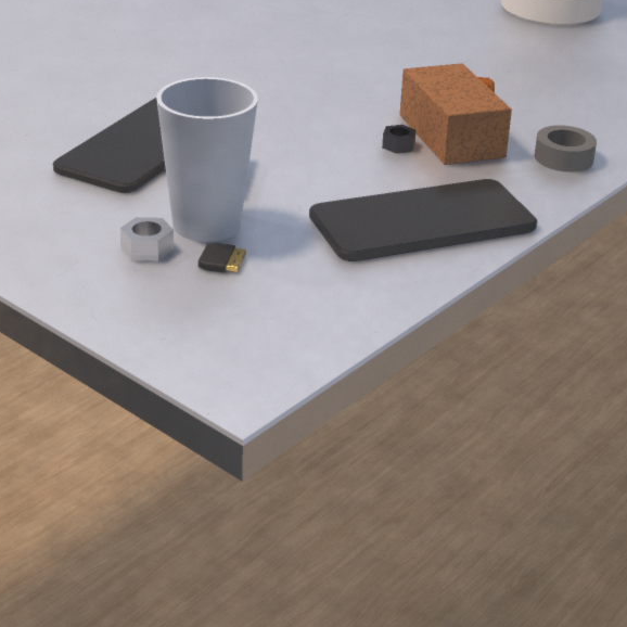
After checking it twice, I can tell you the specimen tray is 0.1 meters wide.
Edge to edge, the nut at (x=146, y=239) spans 0.04 meters.
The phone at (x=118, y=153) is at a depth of 1.07 meters.
